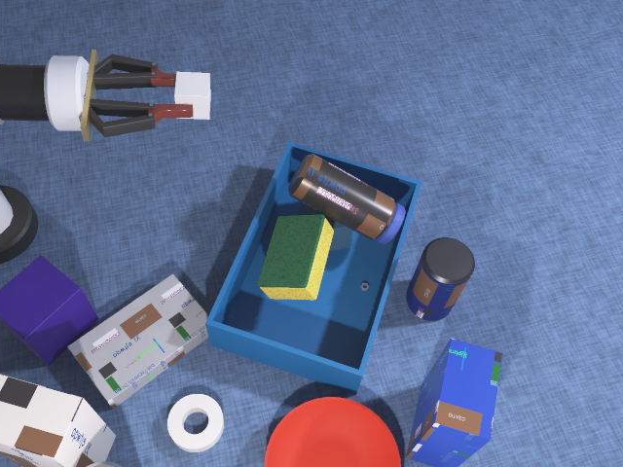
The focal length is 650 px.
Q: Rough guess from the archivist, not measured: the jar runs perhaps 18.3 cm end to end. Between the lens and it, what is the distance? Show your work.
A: Actual size ≈ 15.3 cm
Edges: (296, 172), (400, 228)
Size in the image = √((400 - 296)² + (228 - 172)²) = 118 px
Depth = focal length · actual size / size in the image = 650 · 15.3 / 118 = 84.3 cm
